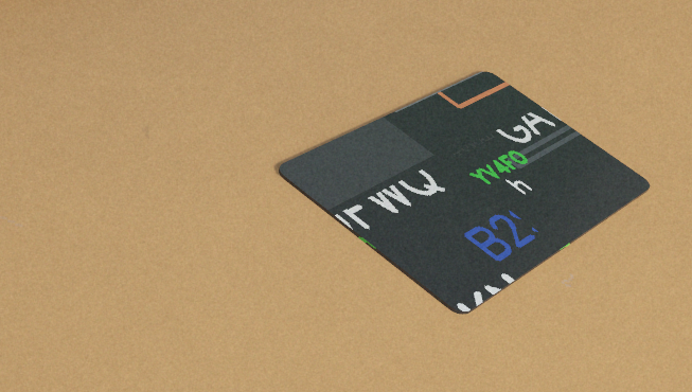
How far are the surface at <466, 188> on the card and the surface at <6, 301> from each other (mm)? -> Roughly 115 millimeters in a straight line.
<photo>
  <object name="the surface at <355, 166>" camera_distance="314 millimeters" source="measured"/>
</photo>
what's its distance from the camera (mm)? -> The camera is 314 millimeters from the surface at <355, 166>.
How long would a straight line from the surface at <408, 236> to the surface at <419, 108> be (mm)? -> 51 millimeters
